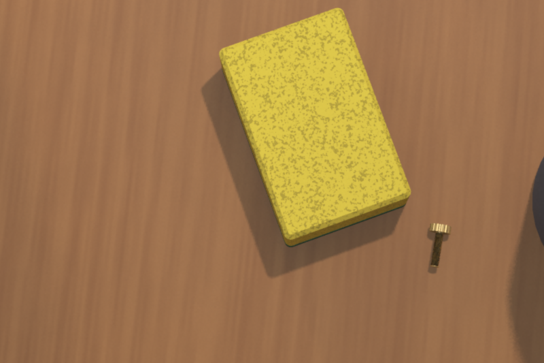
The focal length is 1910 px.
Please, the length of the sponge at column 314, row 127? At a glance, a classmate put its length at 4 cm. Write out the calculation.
Distance from the camera ≈ 83.4 cm
Opposite edges: (279, 28), (351, 225)
Size in pixels = √((351 − 279)² + (225 − 28)²) = 210 px
True size = distance from the camera × size in pixels / focal length = 83.4 × 210 / 1910 = 9.2 cm
